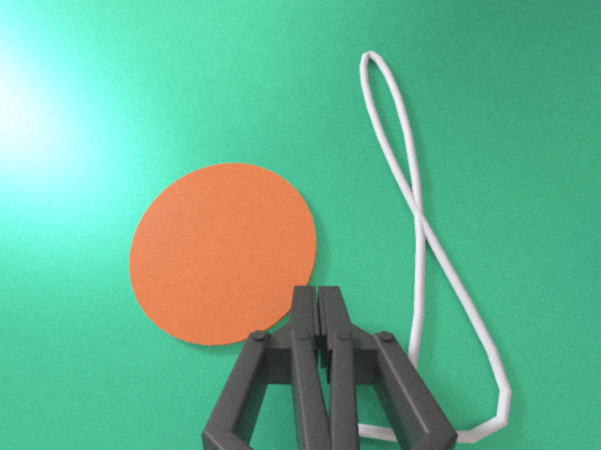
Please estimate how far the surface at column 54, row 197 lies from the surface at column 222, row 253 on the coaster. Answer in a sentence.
The 3D distance between the surface at column 222, row 253 on the coaster and the surface at column 54, row 197 comes to 11.3 cm.
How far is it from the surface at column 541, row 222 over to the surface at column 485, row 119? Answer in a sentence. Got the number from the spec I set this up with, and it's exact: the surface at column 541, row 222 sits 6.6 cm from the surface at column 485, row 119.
Taking depth into account, the surface at column 541, row 222 and the surface at column 485, row 119 are 6.6 cm apart.
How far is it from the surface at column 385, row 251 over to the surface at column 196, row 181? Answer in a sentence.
In the real scene, the surface at column 385, row 251 and the surface at column 196, row 181 are separated by 11.1 cm, point to point.
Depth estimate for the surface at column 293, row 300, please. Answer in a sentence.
The surface at column 293, row 300 has a depth from the camera of 14.9 cm.
